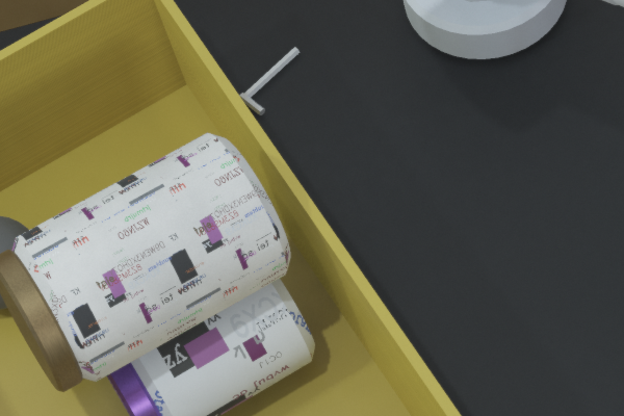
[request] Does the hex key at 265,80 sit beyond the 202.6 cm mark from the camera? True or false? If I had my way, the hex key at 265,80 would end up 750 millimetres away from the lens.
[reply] false
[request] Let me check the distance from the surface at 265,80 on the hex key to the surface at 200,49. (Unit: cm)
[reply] 12.8
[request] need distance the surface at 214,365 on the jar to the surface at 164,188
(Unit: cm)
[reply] 11.4
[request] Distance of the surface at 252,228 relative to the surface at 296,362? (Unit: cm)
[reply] 11.2
